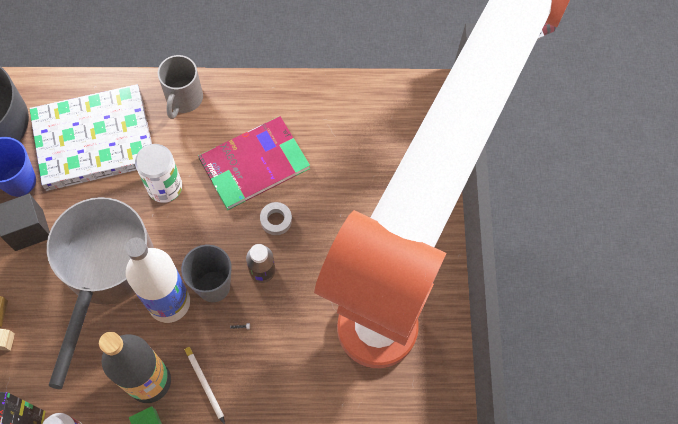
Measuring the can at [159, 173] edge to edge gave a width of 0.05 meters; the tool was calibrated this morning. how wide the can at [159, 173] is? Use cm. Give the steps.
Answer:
True size ≈ 5.0 cm (as stated)
Answer: 5.0 cm
